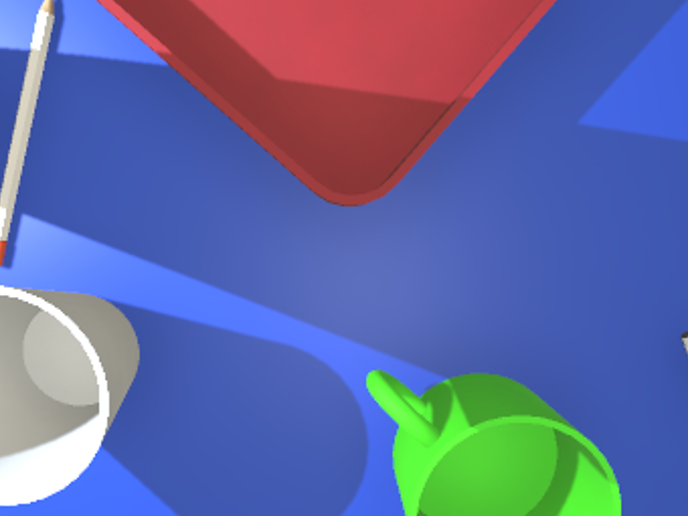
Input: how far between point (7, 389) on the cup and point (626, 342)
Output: 31.7 cm
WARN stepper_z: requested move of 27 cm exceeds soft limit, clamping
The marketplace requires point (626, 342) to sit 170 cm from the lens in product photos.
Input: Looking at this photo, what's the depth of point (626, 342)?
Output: 36.4 cm
